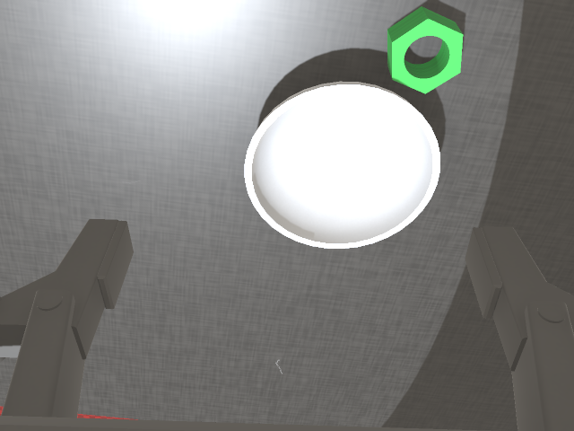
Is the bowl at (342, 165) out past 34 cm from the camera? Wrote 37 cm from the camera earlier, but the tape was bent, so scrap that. No
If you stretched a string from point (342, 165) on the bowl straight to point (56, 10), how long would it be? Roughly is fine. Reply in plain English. It's about 13 cm.
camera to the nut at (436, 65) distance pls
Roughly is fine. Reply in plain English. It's 23 cm away.
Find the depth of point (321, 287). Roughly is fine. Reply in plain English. Around 31 cm.
